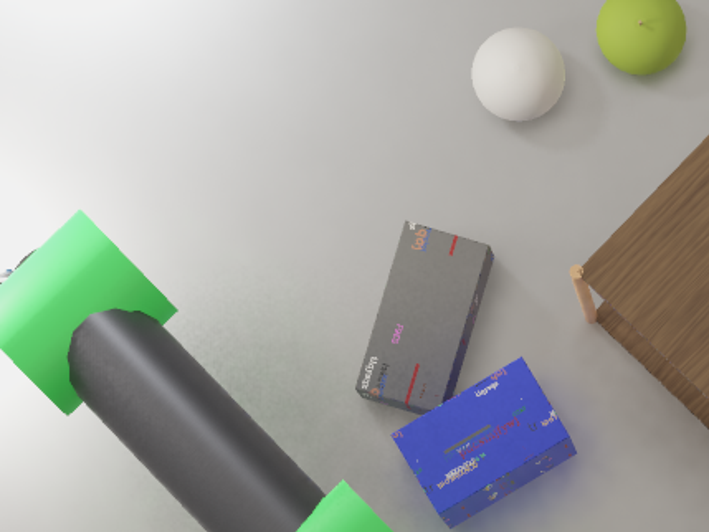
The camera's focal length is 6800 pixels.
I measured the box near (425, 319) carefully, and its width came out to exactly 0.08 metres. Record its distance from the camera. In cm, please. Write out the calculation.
True size = 8.0 cm (given)
Endpoints: (379, 307), (470, 335)
Apparent size = sqrt((470 - 379)^2 + (335 - 307)^2) = 95 px
Depth = focal length * true size / apparent size = 6800 * 8.0 / 95 = 572.6 cm
